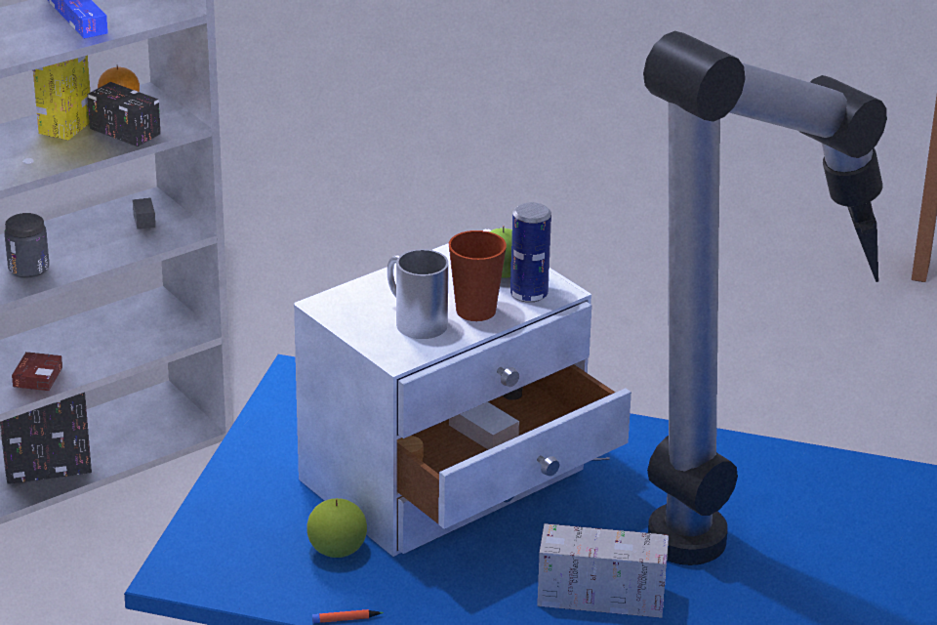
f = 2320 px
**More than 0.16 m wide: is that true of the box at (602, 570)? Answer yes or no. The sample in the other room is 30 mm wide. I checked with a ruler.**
no

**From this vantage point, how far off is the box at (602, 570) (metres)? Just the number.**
3.09

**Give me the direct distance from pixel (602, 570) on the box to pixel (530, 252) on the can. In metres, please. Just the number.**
0.45

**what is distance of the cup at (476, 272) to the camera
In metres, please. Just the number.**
3.13

